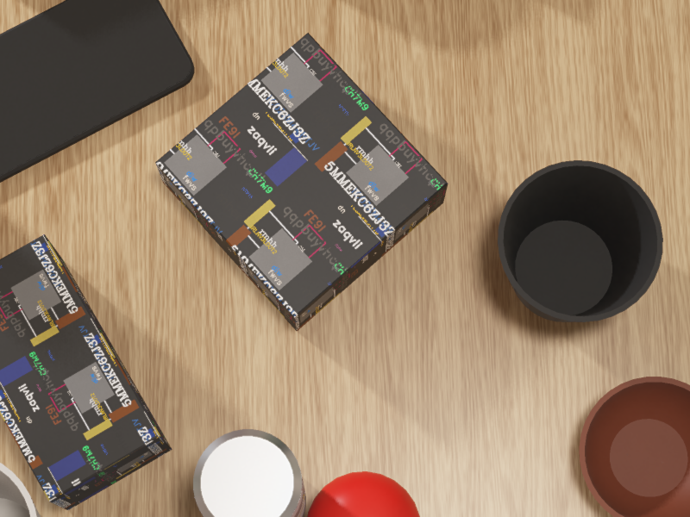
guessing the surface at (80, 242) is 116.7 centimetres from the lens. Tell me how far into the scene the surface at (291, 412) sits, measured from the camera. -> about 106.8 centimetres
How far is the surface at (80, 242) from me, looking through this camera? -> about 108.7 centimetres
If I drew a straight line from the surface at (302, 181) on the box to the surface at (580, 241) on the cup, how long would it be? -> about 16.5 centimetres
